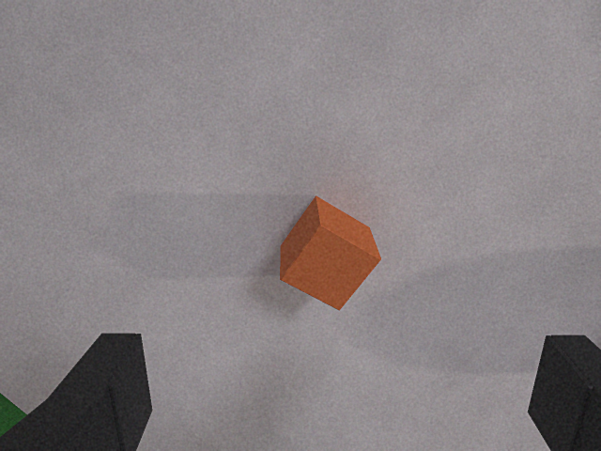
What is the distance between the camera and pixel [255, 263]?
205 millimeters.
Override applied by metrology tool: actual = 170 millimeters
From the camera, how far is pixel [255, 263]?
170 millimeters.
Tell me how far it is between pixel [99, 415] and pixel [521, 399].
191 millimeters.
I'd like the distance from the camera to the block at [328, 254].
143 millimeters.
